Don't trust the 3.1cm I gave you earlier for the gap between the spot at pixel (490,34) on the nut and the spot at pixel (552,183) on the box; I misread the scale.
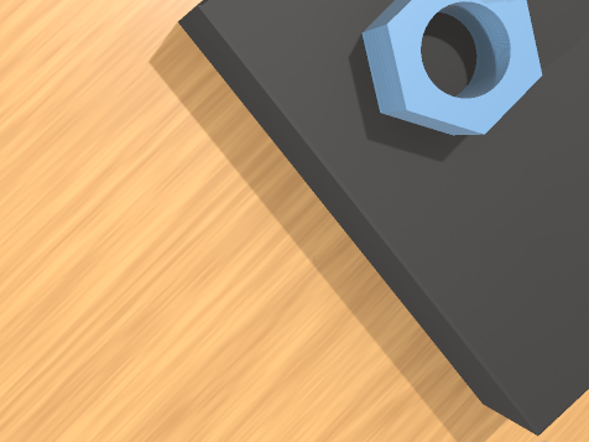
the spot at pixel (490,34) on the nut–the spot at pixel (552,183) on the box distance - 4.1cm.
